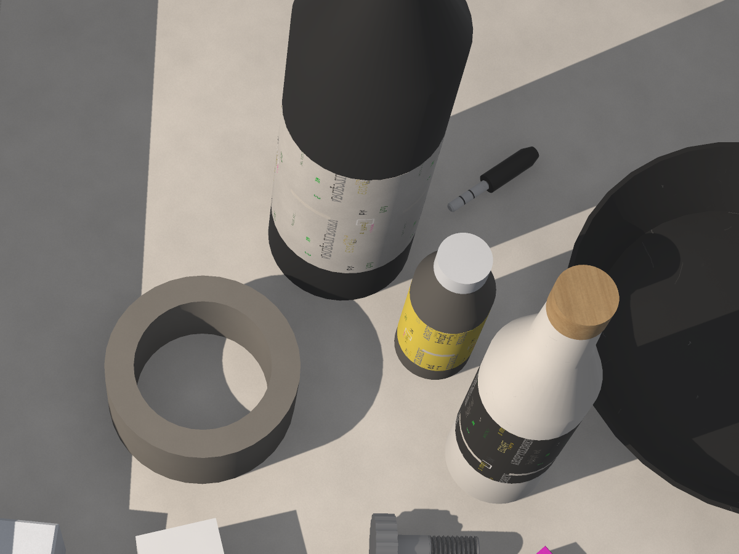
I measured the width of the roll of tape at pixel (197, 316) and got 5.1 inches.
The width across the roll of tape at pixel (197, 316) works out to 5.1 inches.
